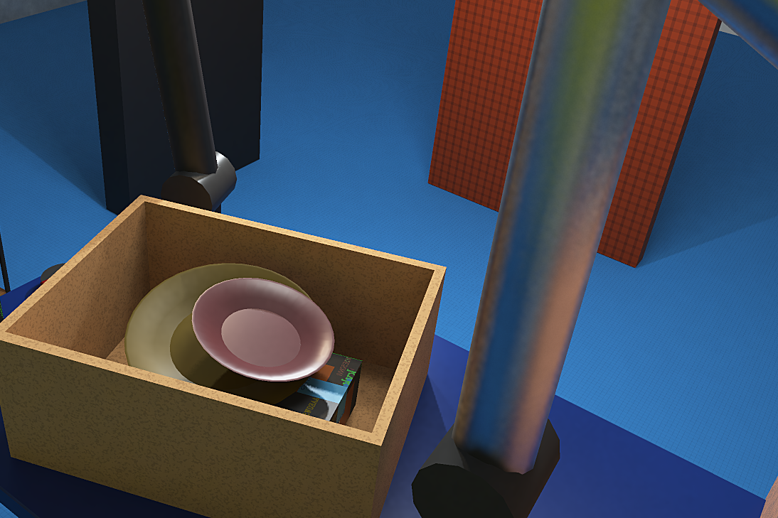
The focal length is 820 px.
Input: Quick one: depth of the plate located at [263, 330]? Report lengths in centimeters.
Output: 91 centimetres.
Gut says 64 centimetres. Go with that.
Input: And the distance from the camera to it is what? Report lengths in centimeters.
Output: 91 centimetres.
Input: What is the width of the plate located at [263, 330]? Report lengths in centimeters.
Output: 15.8 centimetres.
